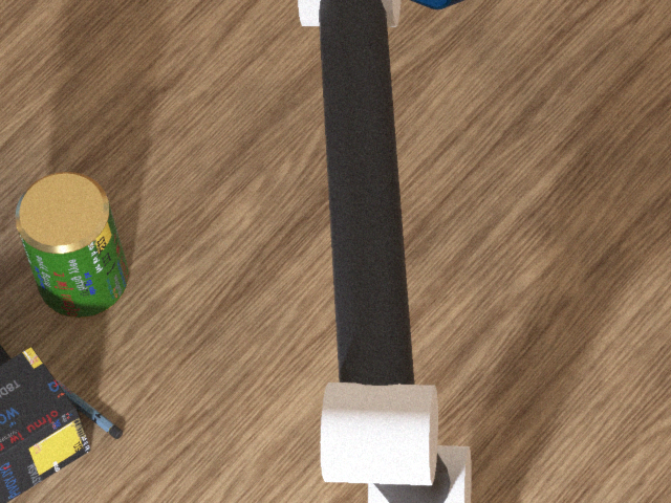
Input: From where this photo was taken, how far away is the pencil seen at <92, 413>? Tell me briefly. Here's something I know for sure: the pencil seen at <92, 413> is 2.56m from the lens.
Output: 2.56m.
